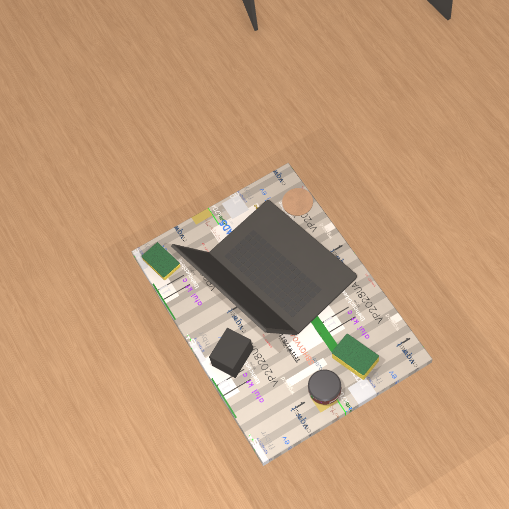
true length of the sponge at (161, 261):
0.1 meters
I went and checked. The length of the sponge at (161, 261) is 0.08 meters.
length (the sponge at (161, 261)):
0.08 meters
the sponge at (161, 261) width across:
0.05 meters
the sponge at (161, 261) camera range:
2.42 meters
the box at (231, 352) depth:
2.27 meters
